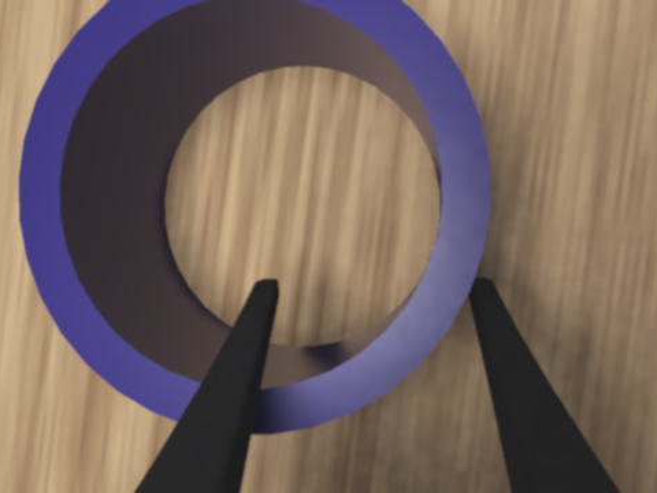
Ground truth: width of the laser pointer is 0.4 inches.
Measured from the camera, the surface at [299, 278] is 6.5 inches away.
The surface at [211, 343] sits 5.9 inches from the camera.
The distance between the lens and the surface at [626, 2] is 5.9 inches.
